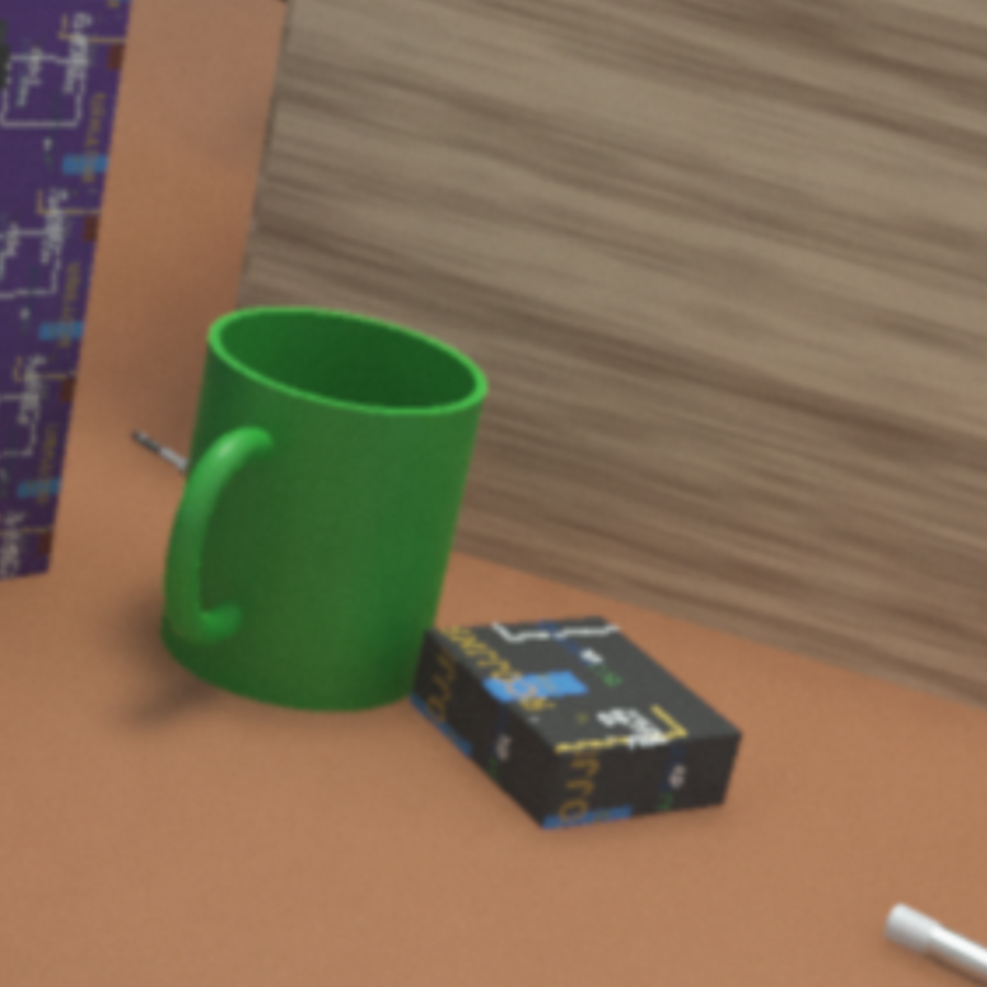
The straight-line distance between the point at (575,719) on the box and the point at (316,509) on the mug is 4 inches.
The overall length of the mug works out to 5.3 inches.
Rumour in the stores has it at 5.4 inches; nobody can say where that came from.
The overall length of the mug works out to 5.3 inches.
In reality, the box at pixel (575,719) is 3.4 inches wide.
